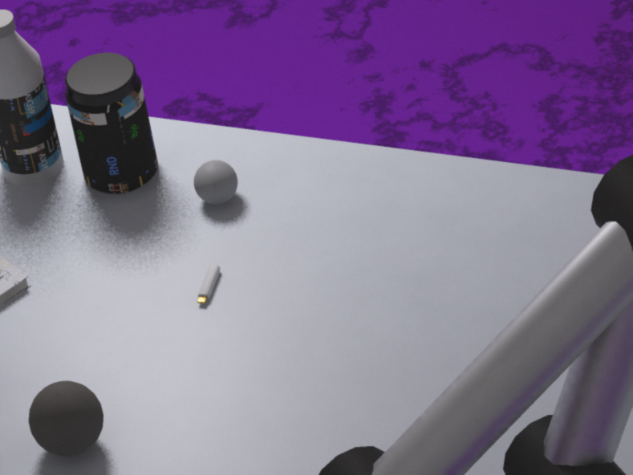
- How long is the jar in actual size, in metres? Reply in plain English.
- The longest visible dimension of the jar is 0.14 metres.
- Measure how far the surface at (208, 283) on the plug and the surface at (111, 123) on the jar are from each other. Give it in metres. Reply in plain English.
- The segment joining the surface at (208, 283) on the plug and the surface at (111, 123) on the jar has a length of 0.19 metres.
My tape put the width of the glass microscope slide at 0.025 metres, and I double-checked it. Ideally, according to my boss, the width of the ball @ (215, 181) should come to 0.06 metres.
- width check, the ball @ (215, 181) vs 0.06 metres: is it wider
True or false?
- false
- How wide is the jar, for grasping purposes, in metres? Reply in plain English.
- The true width of the jar is 0.07 metres.
